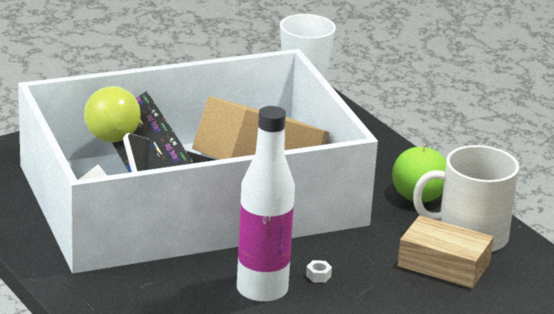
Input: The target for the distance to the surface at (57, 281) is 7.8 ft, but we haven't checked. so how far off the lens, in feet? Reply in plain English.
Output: Along the camera's viewing axis, the surface at (57, 281) is 6.4 ft out.
